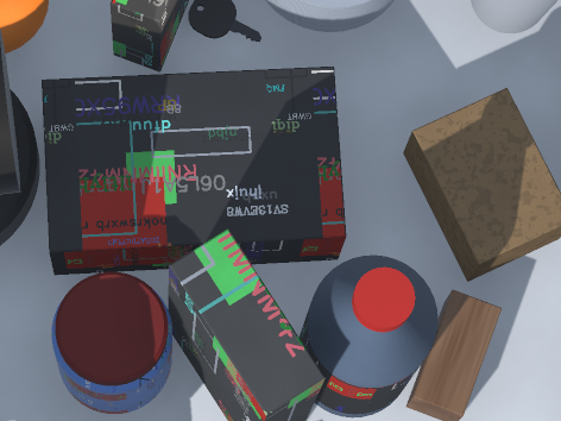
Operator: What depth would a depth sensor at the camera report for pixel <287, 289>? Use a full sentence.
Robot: The range from the camera to pixel <287, 289> is 133.7 cm.
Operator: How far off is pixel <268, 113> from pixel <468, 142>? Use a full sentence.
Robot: The direct distance between pixel <468, 142> and pixel <268, 113> works out to 11.4 cm.
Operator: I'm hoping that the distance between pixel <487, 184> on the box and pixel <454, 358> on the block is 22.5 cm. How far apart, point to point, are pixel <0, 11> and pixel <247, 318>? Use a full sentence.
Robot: A string stretched from pixel <0, 11> to pixel <247, 318> would measure 26.3 cm.
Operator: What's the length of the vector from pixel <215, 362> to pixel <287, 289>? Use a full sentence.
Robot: In the real scene, pixel <215, 362> and pixel <287, 289> are separated by 13.7 cm, point to point.
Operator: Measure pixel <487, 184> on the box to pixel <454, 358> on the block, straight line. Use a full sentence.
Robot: In the real scene, pixel <487, 184> on the box and pixel <454, 358> on the block are separated by 9.8 cm, point to point.
